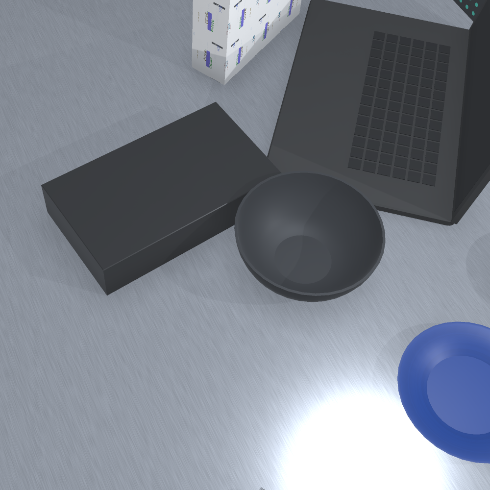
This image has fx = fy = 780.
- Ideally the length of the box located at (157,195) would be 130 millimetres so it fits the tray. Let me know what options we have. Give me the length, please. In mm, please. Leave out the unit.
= 247
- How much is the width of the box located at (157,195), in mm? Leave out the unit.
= 146
